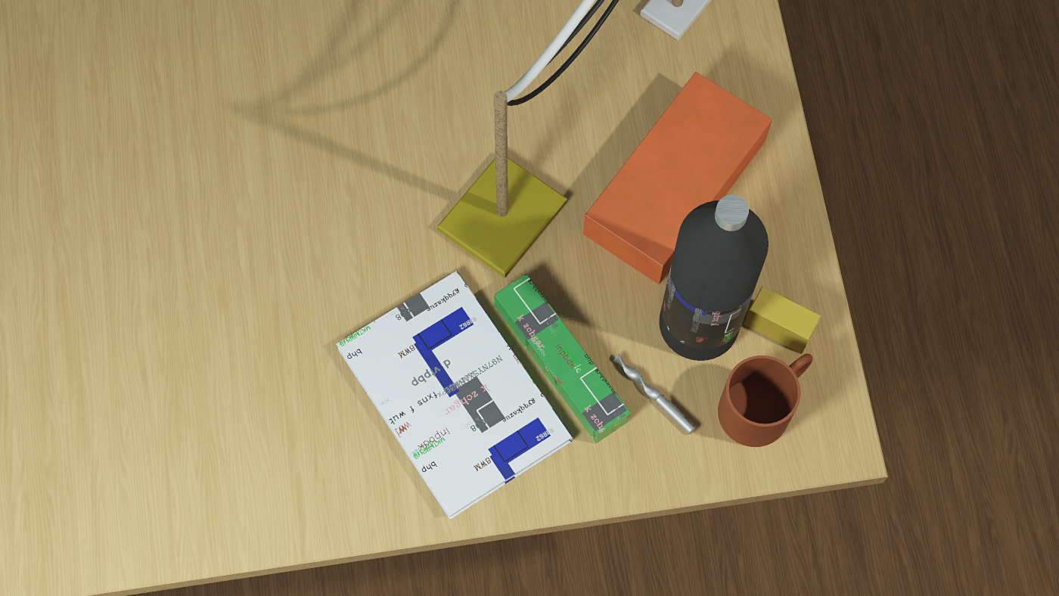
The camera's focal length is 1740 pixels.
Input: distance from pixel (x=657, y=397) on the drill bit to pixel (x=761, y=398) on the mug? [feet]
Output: The distance is about 0.4ft.
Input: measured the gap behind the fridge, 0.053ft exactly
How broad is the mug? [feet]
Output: Probably around 0.3ft.
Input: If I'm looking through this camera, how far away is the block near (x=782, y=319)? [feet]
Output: Looks like 6.1ft.
